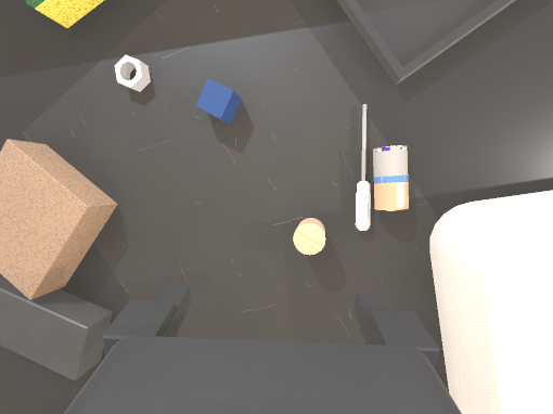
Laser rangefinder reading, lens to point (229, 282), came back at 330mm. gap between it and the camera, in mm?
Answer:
330mm
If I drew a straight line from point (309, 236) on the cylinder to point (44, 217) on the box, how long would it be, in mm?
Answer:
291mm
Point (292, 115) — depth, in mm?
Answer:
302mm
